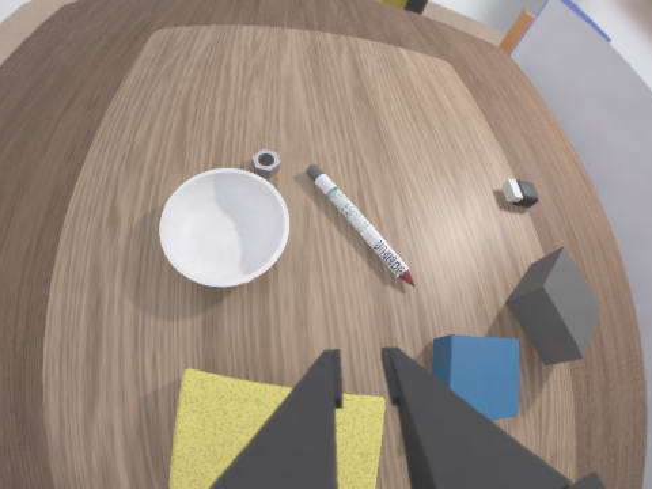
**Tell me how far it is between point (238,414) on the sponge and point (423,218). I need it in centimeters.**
19.9

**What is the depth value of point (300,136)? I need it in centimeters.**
24.8

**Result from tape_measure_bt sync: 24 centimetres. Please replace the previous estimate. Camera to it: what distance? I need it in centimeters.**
24

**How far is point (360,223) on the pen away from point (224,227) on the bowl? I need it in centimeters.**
9.2

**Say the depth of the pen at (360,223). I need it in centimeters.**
20.6

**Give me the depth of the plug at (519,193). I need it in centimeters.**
25.7

